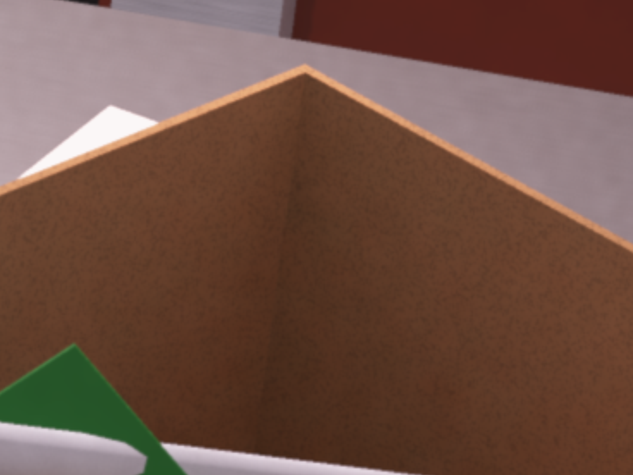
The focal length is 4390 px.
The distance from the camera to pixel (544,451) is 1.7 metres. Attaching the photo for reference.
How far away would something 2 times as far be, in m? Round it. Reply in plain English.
That would be 3.4 metres.
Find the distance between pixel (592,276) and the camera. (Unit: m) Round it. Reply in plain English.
The distance between the lens and pixel (592,276) is 1.7 metres.
